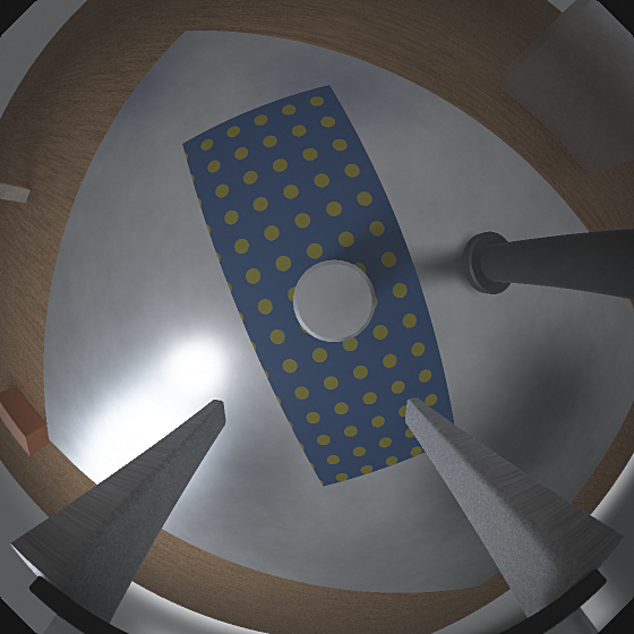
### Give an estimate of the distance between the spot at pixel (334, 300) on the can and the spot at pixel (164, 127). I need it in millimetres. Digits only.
403

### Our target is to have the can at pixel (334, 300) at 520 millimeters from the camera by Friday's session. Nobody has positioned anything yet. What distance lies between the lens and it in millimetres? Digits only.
229

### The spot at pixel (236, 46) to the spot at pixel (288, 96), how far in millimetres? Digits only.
184

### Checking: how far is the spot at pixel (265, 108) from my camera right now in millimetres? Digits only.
297

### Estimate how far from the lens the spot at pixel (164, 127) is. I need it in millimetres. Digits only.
301

